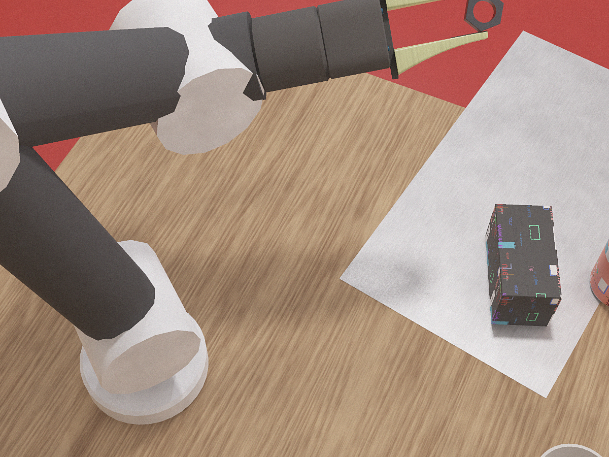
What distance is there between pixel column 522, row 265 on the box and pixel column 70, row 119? about 57.6 centimeters
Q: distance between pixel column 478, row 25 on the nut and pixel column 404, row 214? about 38 centimeters
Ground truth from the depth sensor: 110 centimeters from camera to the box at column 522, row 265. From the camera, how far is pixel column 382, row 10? about 86.7 centimeters
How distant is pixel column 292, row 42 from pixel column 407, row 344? about 43.2 centimeters
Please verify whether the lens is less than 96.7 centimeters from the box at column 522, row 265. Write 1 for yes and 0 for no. 0
